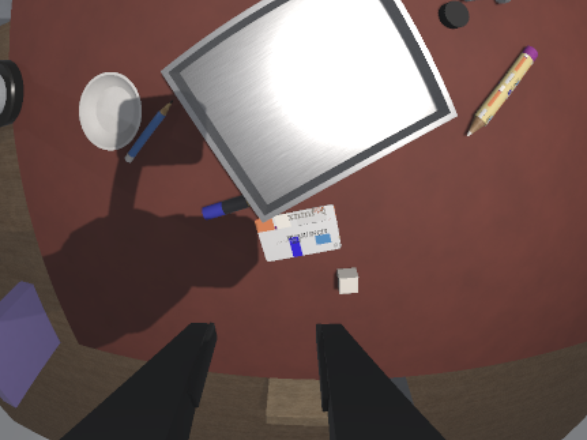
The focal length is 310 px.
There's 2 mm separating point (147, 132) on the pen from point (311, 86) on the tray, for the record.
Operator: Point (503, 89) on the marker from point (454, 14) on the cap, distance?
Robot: 91 mm.
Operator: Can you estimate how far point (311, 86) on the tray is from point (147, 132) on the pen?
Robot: It looks closer to 169 mm, so I'd double-check that 2 mm.
